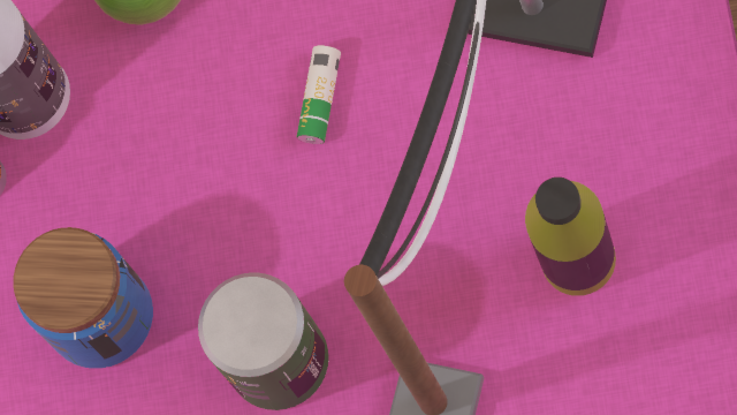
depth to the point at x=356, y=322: 2.28 m
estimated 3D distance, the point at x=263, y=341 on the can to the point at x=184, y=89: 0.26 m
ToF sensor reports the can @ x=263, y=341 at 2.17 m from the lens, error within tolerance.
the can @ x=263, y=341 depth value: 2.17 m
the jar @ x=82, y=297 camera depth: 2.2 m
